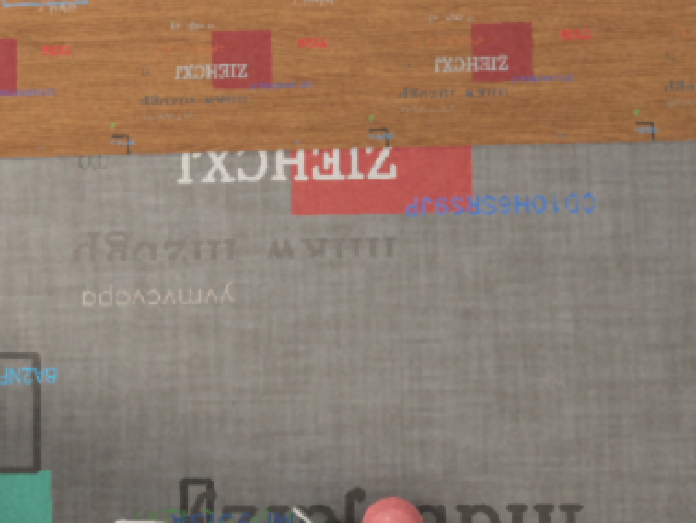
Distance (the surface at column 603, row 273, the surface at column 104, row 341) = 25 cm.
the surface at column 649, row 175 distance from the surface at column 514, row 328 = 10 cm.
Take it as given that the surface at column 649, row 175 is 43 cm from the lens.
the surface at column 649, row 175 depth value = 43 cm.
